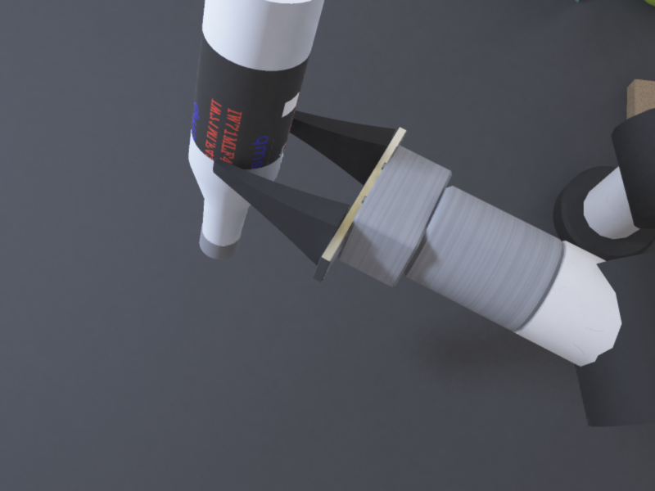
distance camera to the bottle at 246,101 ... 0.354 metres
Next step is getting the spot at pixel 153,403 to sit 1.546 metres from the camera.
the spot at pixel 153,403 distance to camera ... 0.696 metres
